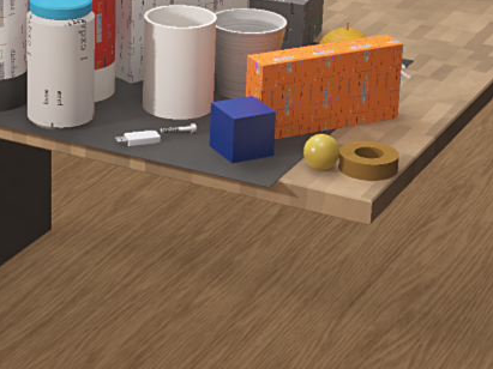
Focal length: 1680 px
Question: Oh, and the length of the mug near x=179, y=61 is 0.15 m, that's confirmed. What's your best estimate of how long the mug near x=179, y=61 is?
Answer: That's given as 0.15 m.

